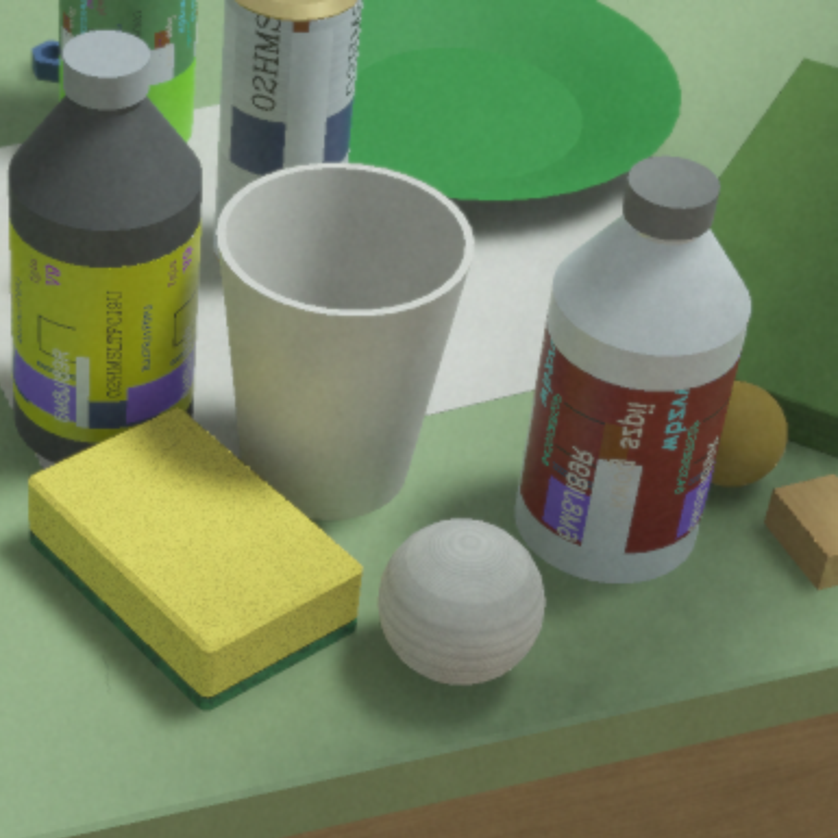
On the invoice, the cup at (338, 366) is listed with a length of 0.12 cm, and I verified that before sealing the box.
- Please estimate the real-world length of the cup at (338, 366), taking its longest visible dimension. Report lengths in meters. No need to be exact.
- I think there's been a mix-up: it looks like 0.12 m, not 0.12 cm.
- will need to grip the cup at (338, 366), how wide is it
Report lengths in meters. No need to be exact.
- 0.08 m
